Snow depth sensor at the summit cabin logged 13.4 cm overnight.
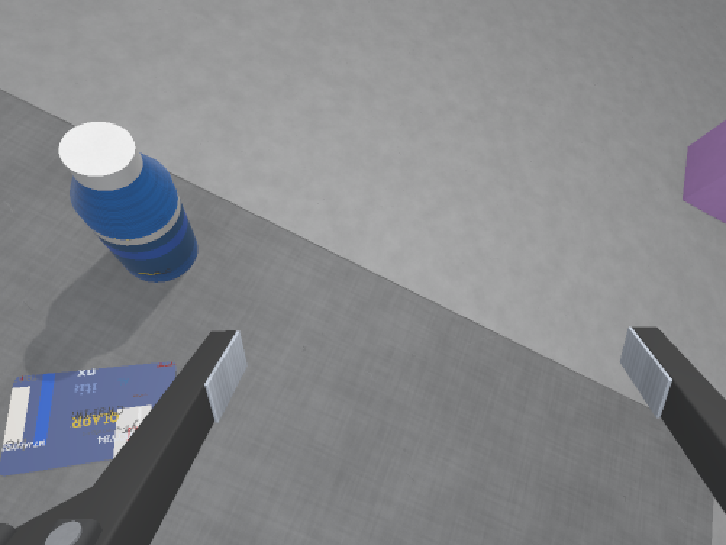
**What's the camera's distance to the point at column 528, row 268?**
135.6 cm

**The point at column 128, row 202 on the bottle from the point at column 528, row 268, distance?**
130.2 cm

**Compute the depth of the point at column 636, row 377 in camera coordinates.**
10.9 cm

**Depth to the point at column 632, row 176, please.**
158.5 cm

